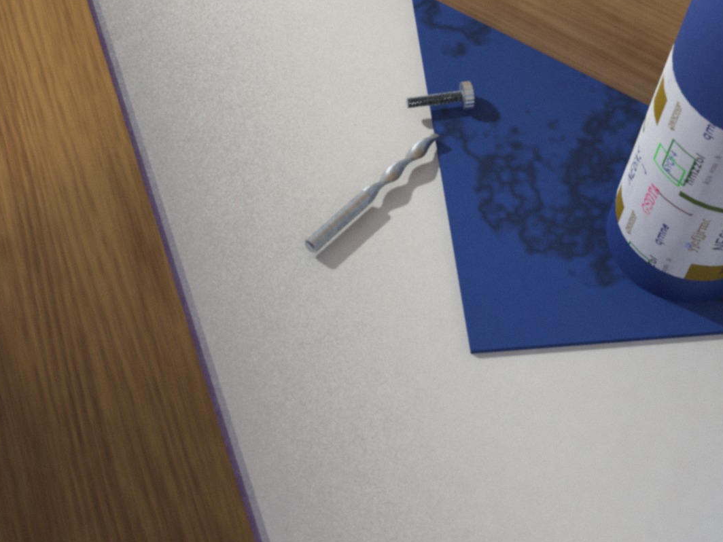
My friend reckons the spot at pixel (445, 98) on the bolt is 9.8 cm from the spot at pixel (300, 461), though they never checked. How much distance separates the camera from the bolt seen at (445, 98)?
~47.2 cm
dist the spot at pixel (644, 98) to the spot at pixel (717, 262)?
~8.4 cm
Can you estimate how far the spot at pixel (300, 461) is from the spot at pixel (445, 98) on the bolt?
~13.8 cm
